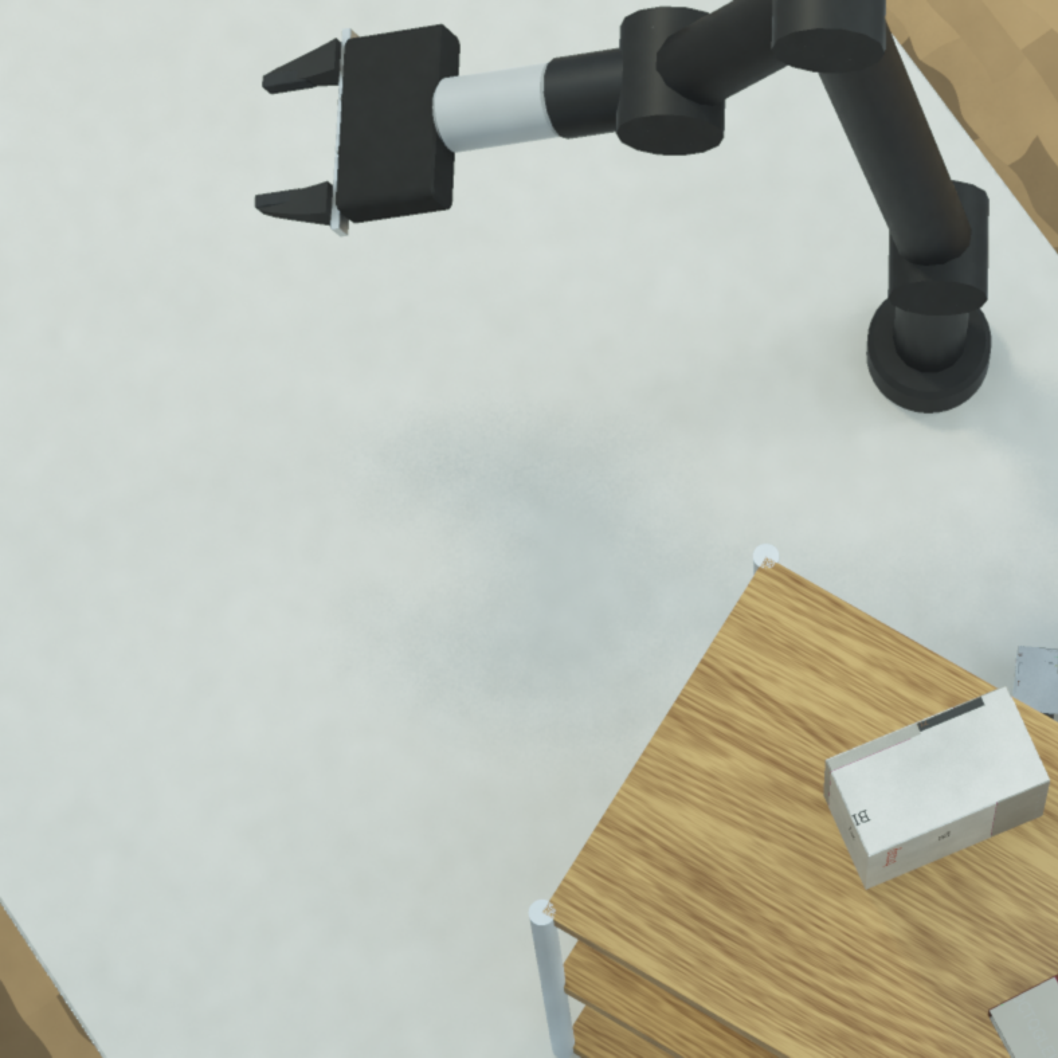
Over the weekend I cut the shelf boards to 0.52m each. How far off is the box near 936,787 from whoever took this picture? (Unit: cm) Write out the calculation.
Physical size ≈ 11.6 cm
Edges: (838, 827), (1033, 746)
Size in pixels = sqrt((1033 - 838)^2 + (827 - 746)^2) = 211 px
Focal length ≈ 5060 px
Depth = focal length * physical size / size in pixels = 5060 * 11.6 / 211 = 278.2 cm
